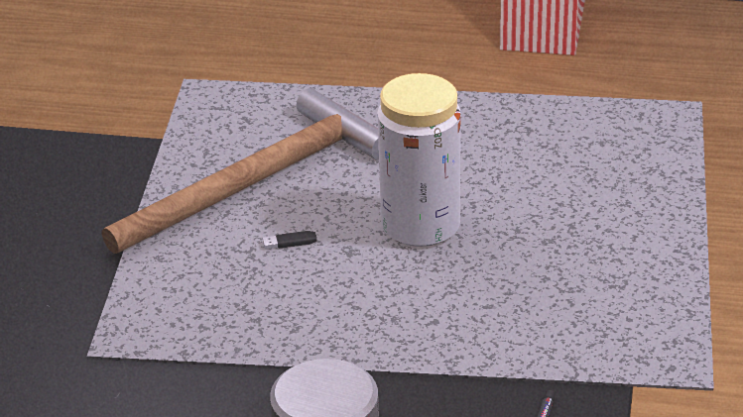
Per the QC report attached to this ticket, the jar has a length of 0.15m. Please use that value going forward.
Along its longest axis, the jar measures 0.15m.
